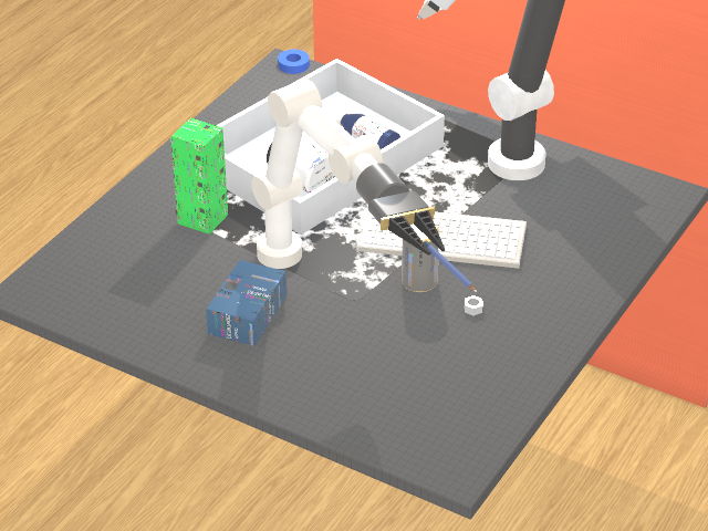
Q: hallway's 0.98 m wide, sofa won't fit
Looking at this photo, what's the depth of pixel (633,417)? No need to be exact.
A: about 4.1 m
